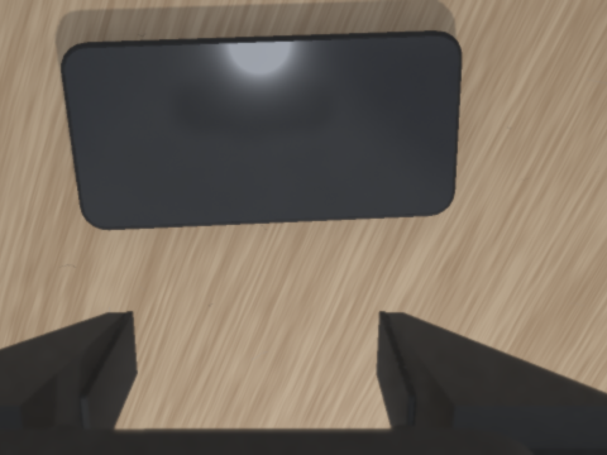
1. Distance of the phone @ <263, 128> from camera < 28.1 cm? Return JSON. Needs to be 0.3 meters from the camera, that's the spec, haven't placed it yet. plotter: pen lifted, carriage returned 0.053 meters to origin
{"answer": true}
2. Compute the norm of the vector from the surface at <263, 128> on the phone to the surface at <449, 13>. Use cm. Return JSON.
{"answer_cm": 8.1}
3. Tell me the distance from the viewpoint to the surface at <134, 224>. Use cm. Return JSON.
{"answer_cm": 24.7}
